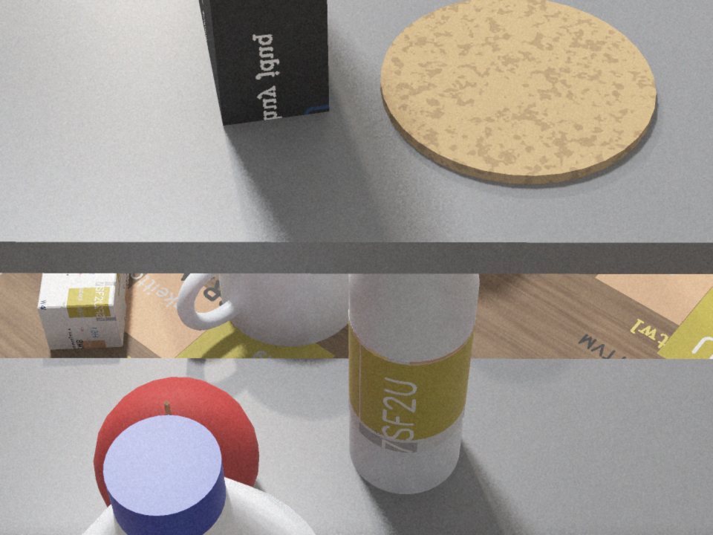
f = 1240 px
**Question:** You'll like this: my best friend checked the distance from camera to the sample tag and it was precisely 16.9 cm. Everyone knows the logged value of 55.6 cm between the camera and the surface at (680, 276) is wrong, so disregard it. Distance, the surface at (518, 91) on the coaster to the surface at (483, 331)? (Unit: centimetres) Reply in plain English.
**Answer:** I get 32.2 centimetres.

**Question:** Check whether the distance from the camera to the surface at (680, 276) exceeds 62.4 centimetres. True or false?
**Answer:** True.

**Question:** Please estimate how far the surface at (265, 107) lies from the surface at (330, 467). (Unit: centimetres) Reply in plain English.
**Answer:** About 28.5 centimetres, straight-line.

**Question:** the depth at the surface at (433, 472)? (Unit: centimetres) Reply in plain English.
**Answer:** That's 64 centimetres.

